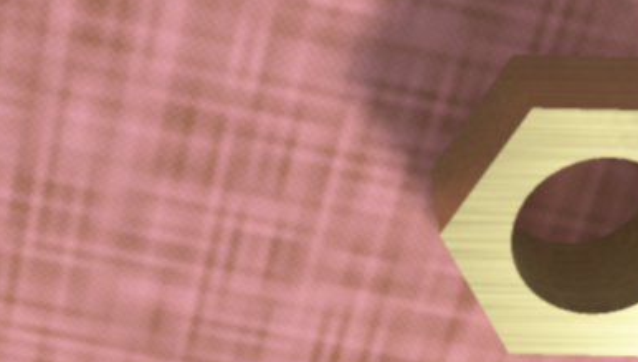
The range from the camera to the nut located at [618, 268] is 3.6 inches.
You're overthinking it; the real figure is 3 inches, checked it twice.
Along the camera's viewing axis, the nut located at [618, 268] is 3 inches out.
